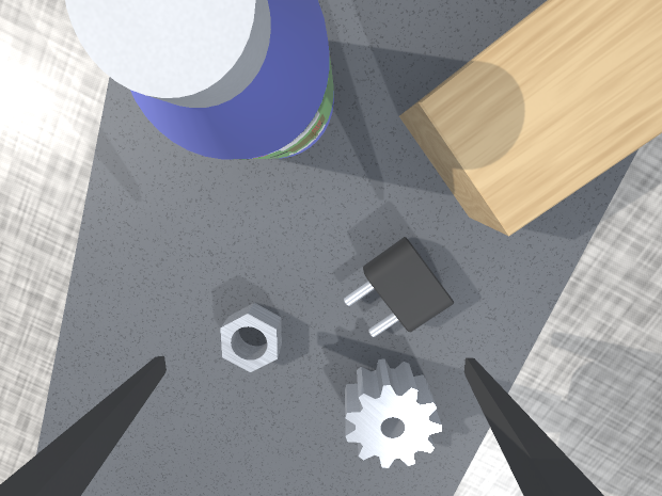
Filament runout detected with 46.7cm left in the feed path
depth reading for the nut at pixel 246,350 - 18.3cm
